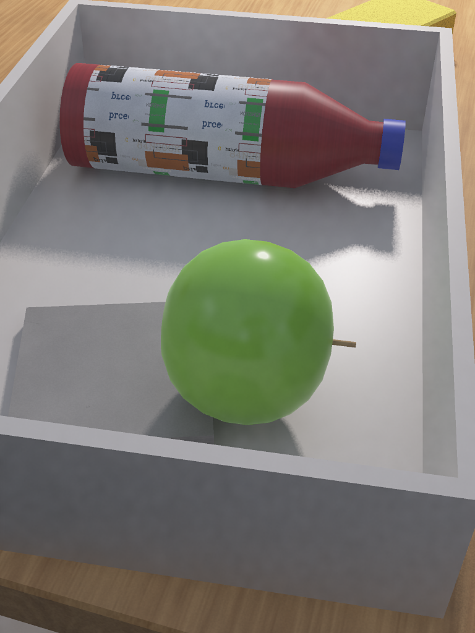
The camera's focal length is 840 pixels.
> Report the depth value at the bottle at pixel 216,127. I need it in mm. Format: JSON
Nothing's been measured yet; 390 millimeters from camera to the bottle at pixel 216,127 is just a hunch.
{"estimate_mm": 495}
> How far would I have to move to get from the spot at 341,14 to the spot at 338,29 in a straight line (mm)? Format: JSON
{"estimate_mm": 124}
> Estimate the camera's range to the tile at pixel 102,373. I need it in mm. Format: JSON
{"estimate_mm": 399}
